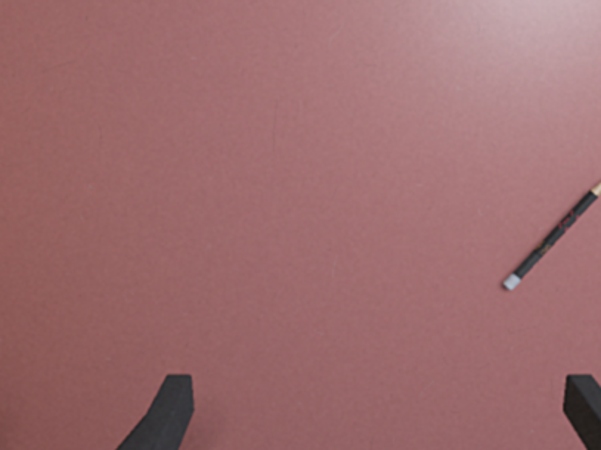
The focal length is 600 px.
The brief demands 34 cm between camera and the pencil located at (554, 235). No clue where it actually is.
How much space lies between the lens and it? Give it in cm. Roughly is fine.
around 38 cm
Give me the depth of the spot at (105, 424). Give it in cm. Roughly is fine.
around 46 cm
